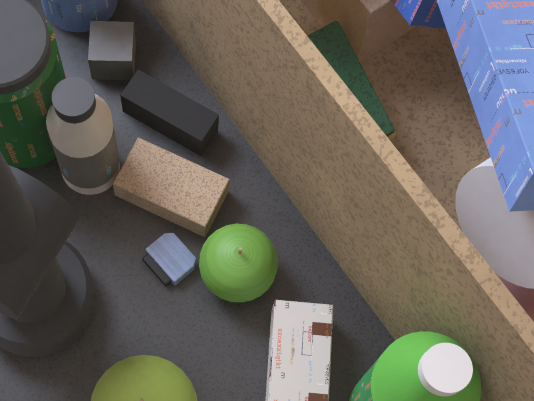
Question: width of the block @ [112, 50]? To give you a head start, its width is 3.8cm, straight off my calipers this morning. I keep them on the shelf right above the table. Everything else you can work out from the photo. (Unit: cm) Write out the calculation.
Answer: True size ≈ 3.8 cm (your figure)
Answer: 3.8 cm
